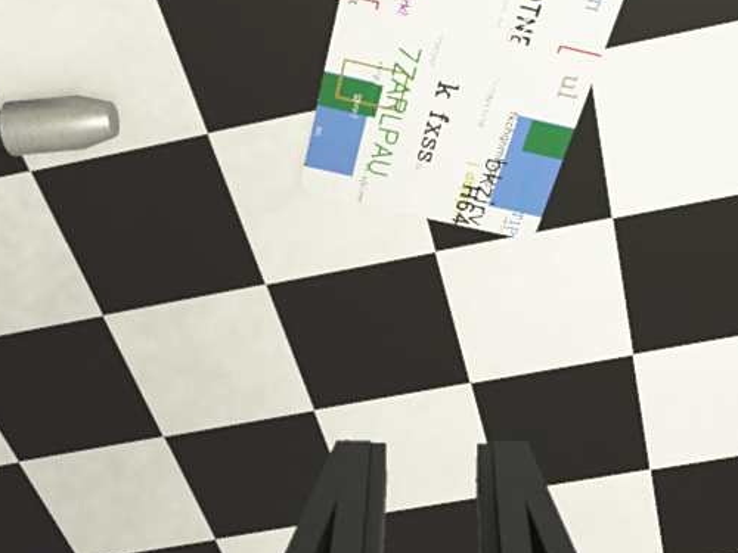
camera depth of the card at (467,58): 21.6 centimeters.
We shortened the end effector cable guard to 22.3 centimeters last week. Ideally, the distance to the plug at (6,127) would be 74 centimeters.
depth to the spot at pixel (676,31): 21.2 centimeters.
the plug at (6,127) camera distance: 21.9 centimeters.
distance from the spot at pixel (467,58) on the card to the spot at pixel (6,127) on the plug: 9.4 centimeters.
